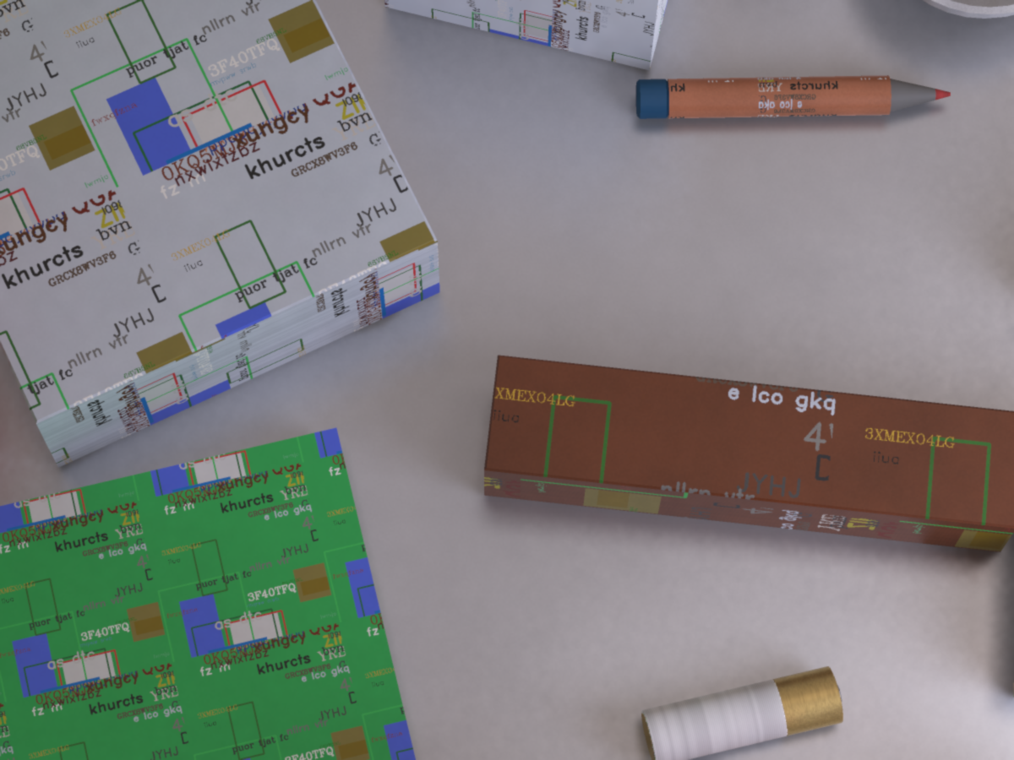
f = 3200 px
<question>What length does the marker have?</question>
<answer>It's 120 millimetres long.</answer>
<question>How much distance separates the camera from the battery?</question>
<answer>Maybe 1143 millimetres.</answer>
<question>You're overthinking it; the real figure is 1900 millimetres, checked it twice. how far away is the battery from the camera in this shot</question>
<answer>According to the information above, 1900 millimetres.</answer>
